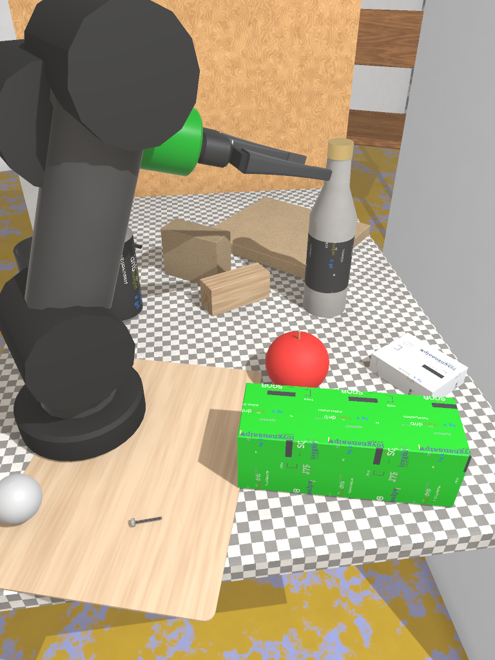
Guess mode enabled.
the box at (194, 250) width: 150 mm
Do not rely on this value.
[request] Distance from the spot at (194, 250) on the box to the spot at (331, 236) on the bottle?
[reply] 213 mm
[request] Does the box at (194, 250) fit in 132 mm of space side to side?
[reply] yes
